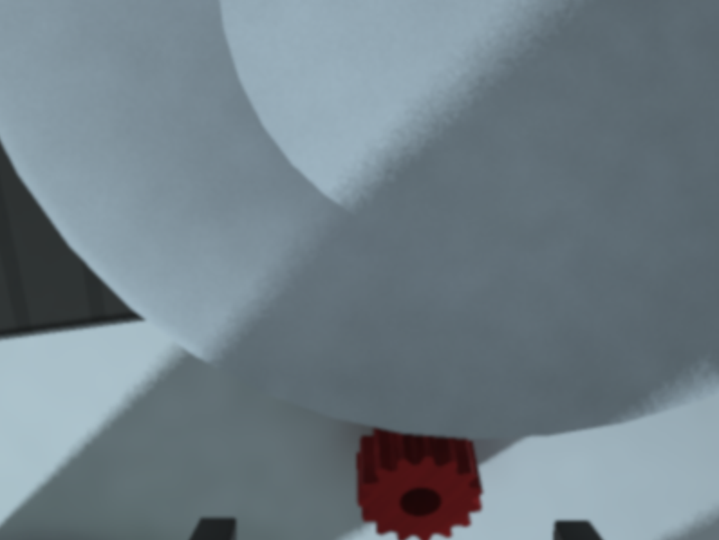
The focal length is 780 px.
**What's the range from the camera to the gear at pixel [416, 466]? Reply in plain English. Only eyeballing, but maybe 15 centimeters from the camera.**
Looks like 17.5 centimeters.

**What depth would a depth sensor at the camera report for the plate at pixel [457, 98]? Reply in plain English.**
Estimated at 14.1 centimeters.

